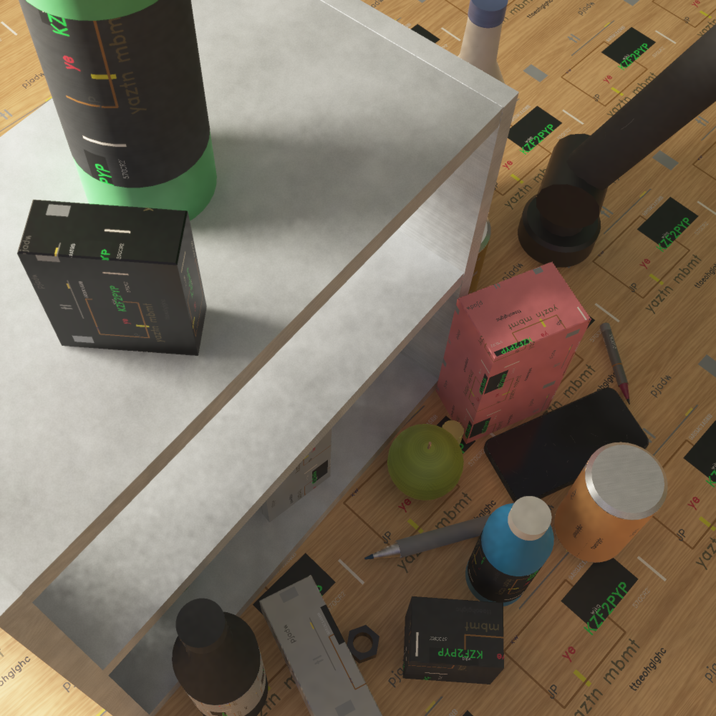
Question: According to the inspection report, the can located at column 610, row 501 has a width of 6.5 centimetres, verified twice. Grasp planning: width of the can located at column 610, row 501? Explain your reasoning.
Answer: Real span = 6.5 cm (given)
Answer: 6.5 cm
